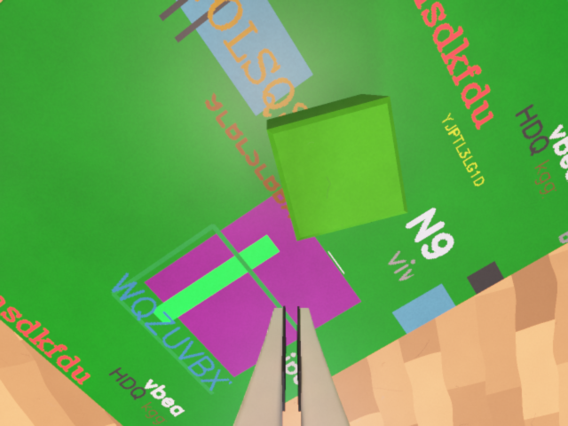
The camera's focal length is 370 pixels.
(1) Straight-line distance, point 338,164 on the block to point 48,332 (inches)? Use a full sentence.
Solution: The direct distance between point 338,164 on the block and point 48,332 works out to 4.8 in.
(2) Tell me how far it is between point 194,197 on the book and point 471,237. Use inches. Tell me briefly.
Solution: Straight-line distance, point 194,197 on the book to point 471,237: 3.8 in.
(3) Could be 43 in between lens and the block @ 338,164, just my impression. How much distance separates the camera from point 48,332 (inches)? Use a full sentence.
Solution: Point 48,332 has a depth from the camera of 5.3 in.
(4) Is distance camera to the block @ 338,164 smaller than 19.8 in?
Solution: Yes.
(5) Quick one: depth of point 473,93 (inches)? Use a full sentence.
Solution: In camera coordinates, point 473,93 has a depth of 4.4 in.
